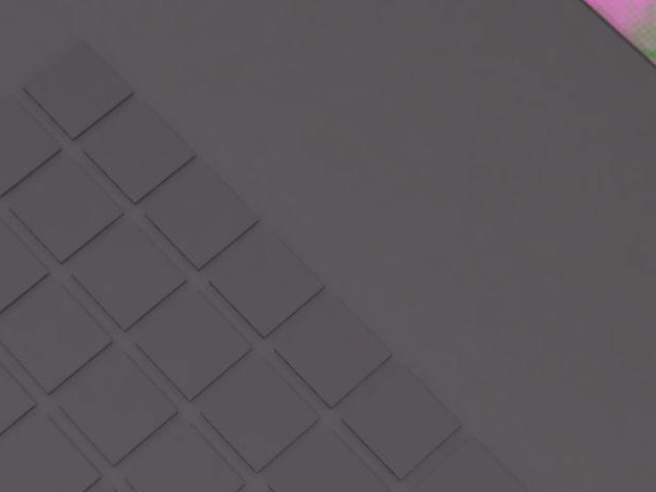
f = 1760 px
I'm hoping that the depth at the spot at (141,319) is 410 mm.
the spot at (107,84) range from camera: 358 mm
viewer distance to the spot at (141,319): 340 mm
